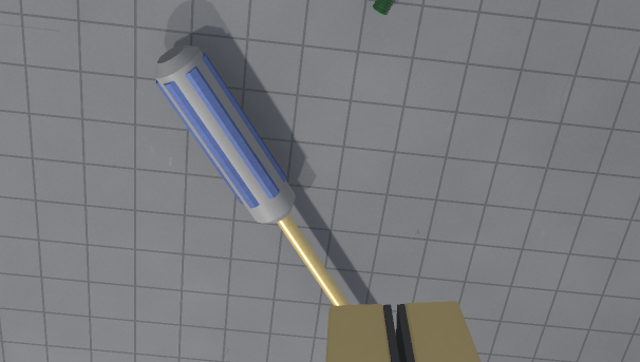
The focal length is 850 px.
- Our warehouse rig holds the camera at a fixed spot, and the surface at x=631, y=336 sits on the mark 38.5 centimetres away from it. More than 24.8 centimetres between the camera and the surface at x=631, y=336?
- Yes.
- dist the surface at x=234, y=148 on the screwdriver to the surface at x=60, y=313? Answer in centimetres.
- Straight-line distance, the surface at x=234, y=148 on the screwdriver to the surface at x=60, y=313: 13.2 centimetres.
